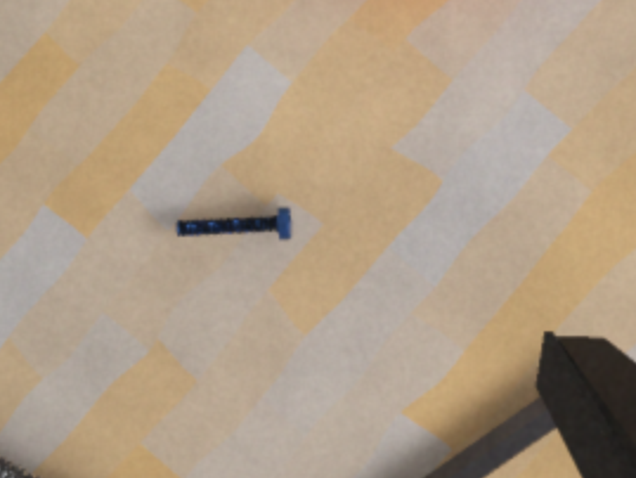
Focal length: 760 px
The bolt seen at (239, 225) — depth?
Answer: 176 millimetres from the camera.
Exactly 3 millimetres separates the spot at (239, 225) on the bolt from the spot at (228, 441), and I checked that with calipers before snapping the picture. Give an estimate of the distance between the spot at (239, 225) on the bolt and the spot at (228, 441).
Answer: About 52 millimetres, going by the photo. Is 3 millimetres a typo?
